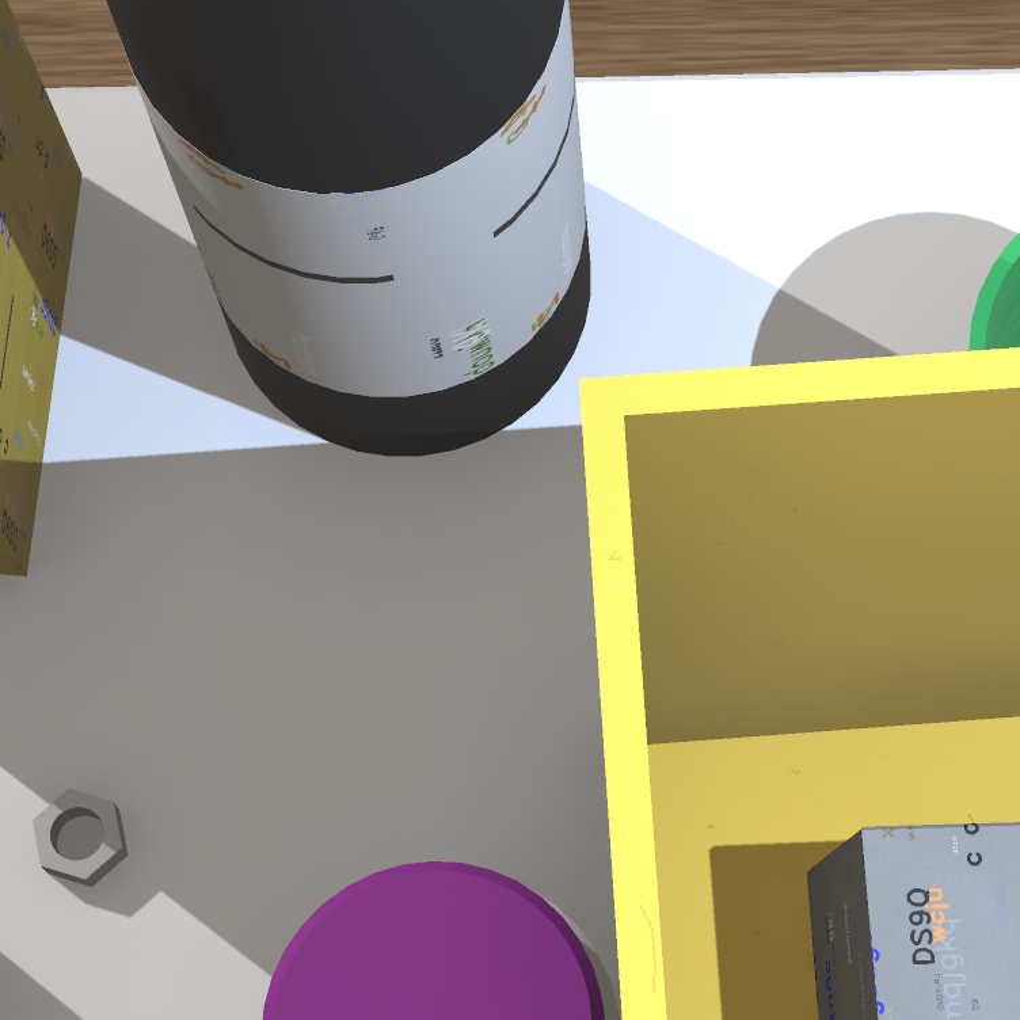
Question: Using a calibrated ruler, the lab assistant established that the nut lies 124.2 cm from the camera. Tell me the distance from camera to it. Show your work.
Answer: Distance ≈ 124.2 cm, as given
No estimate is needed, so the answer is 124.2 cm.
